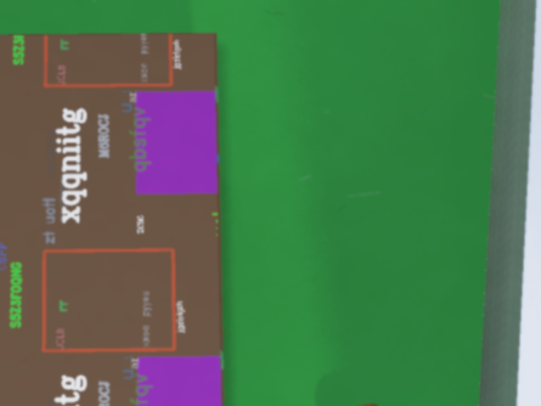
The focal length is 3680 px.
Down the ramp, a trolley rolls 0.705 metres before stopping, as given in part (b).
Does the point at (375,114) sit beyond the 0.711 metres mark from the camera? yep
